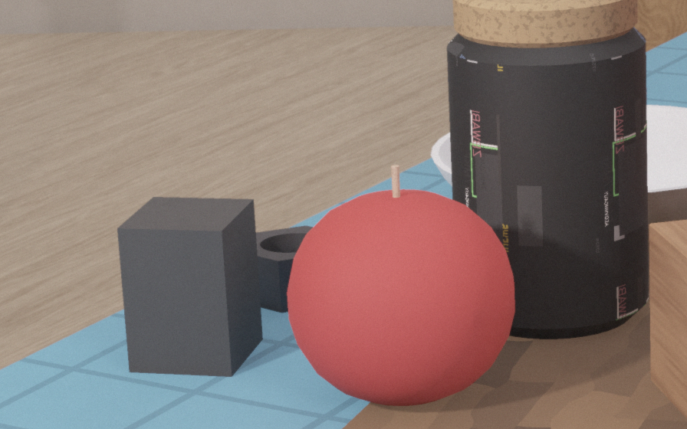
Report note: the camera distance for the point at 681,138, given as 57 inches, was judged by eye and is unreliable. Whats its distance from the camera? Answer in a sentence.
The point at 681,138 is at a depth of 38.3 inches.
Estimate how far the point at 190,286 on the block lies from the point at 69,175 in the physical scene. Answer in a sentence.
Between the point at 190,286 on the block and the point at 69,175, the distance is 108 inches.
